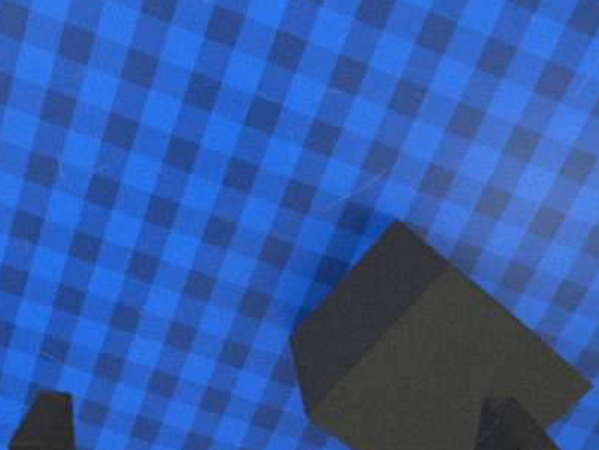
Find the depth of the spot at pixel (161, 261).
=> The z-distance from the camera to the spot at pixel (161, 261) is 281 millimetres.
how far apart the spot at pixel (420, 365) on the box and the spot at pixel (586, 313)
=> Measured in 3D, the distance from the spot at pixel (420, 365) on the box to the spot at pixel (586, 313) is 126 millimetres.
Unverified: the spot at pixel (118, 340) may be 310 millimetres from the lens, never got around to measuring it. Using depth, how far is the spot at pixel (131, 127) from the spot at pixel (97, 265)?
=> Going straight from the spot at pixel (131, 127) to the spot at pixel (97, 265) covers 66 millimetres.
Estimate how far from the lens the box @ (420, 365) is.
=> The camera is separated from the box @ (420, 365) by 227 millimetres.
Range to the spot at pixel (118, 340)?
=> The z-distance from the camera to the spot at pixel (118, 340) is 288 millimetres.
